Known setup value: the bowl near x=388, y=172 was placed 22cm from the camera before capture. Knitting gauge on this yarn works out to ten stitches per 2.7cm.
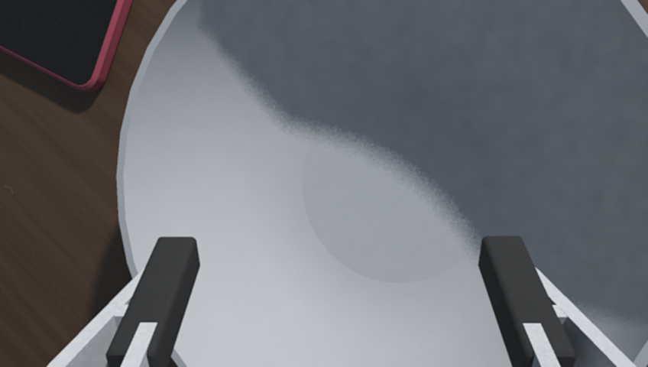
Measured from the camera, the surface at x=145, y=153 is 21.3cm away.
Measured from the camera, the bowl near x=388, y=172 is 22cm away.
